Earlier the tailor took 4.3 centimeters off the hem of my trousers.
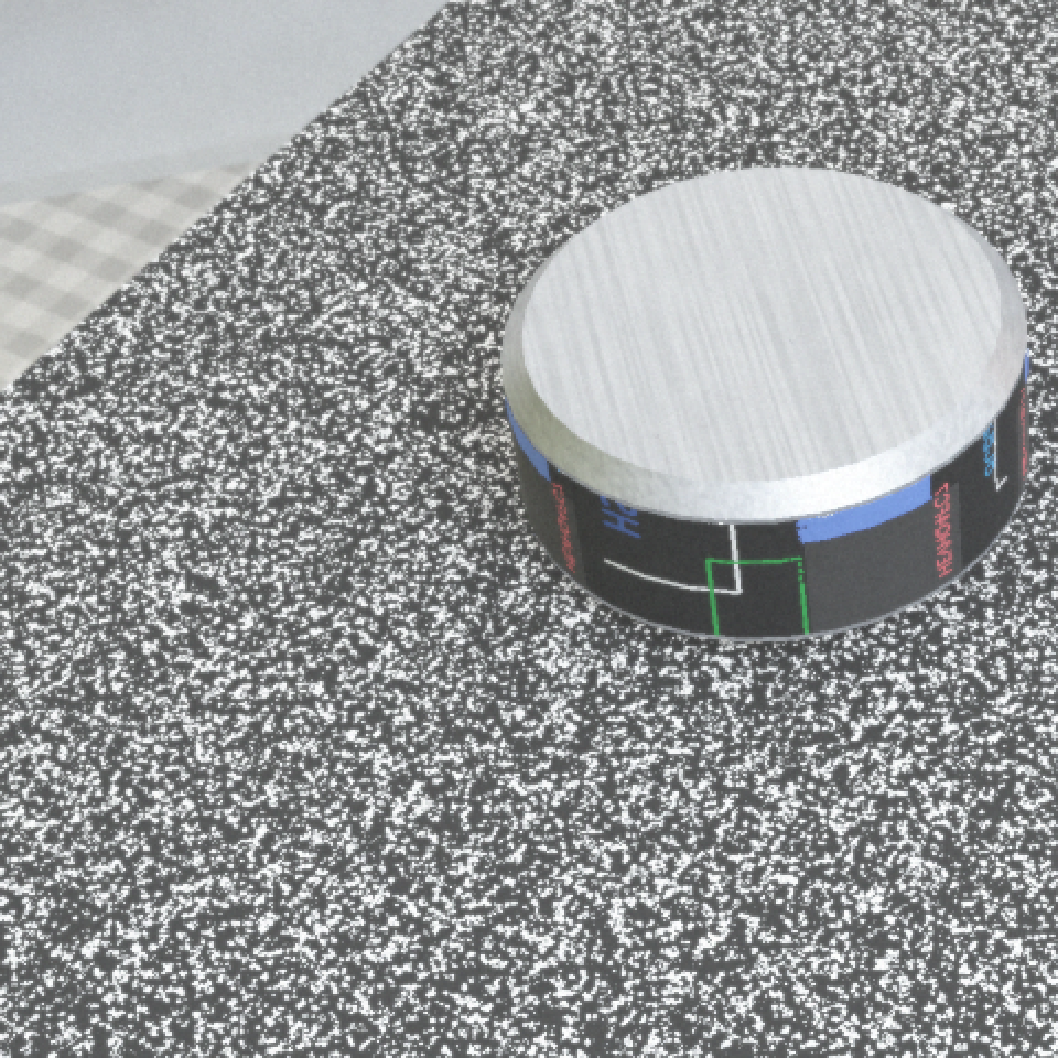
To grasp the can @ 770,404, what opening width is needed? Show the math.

Depth ~ 49.4 cm
Endpoints: (505, 404), (1028, 404)
Size in pixels = 1028 - 505 = 523 px
Focal length ~ 3120 px
Physical size = depth * size in pixels / focal length = 49.4 * 523 / 3120 = 8.3 cm
